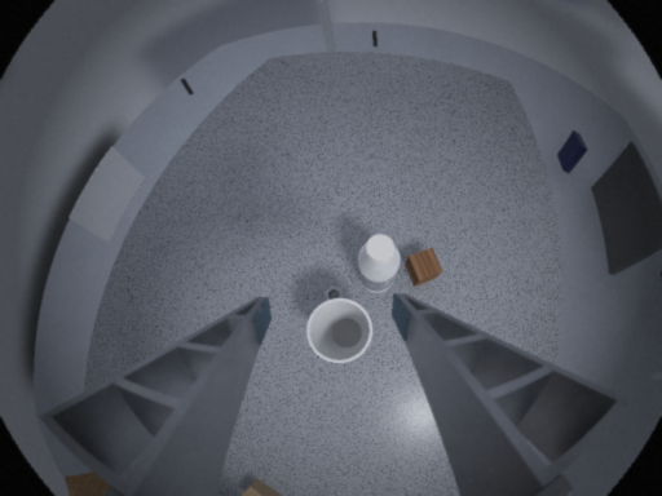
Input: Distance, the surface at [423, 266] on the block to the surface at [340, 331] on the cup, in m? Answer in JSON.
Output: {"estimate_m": 0.15}
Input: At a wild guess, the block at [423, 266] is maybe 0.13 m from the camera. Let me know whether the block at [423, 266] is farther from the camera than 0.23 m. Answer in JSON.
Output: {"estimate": true}
